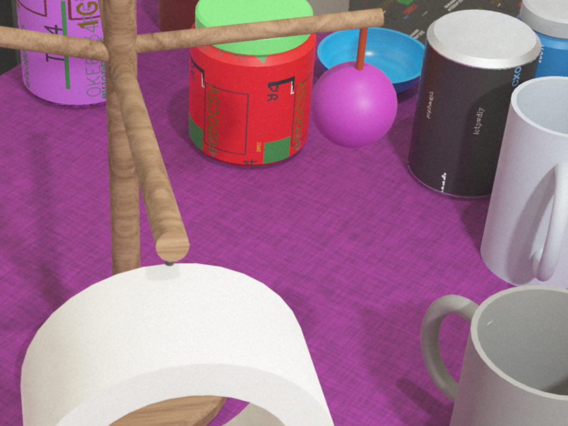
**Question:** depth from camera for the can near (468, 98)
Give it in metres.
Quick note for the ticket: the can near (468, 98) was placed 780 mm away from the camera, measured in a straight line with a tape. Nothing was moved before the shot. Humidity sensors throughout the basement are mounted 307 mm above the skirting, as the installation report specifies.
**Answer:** 0.78 metres

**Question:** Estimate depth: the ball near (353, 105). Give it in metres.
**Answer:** 0.578 metres

